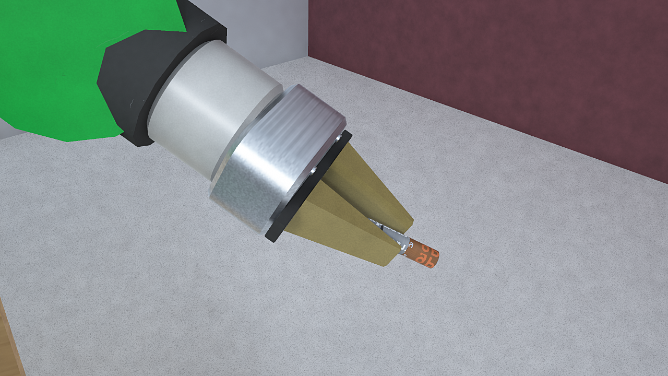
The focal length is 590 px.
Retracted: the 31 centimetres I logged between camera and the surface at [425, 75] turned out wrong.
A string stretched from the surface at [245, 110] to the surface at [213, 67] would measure 2.7 centimetres.
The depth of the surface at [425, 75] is 271.1 centimetres.
